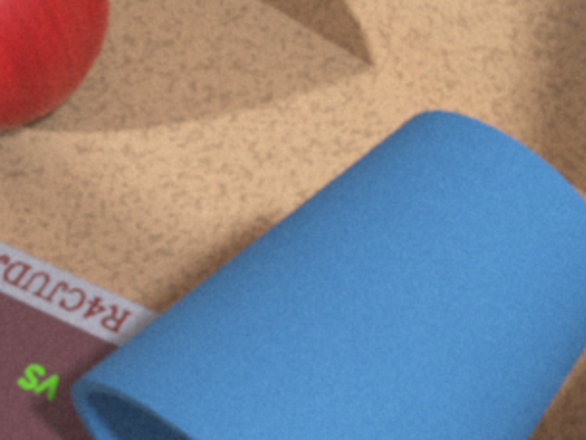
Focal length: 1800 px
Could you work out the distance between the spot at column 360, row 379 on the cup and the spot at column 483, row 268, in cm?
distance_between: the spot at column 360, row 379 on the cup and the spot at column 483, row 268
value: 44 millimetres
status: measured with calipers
4.4 cm.
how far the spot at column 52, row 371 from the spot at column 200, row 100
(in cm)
20.3 cm.
